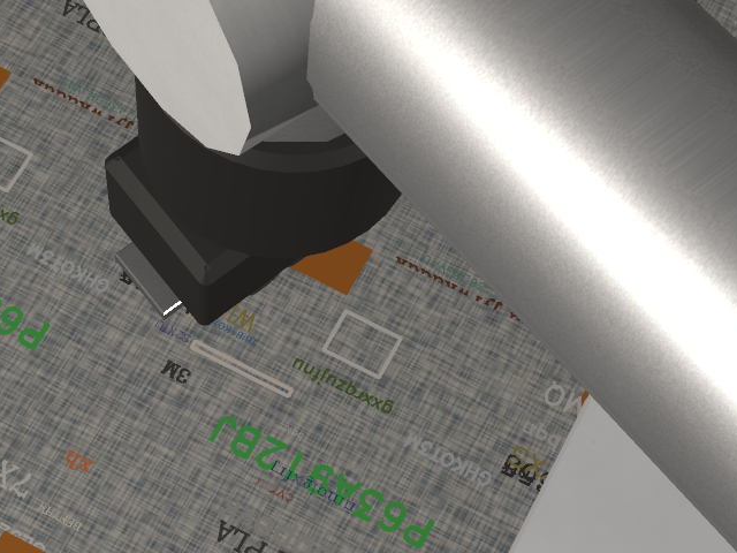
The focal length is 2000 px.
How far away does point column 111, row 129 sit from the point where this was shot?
About 64.5 in.

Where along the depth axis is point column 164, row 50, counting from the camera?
About 15 in.

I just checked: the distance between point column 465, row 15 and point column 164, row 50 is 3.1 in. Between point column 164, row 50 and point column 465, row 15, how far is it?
3.1 in.

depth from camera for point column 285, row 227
About 20.7 in.

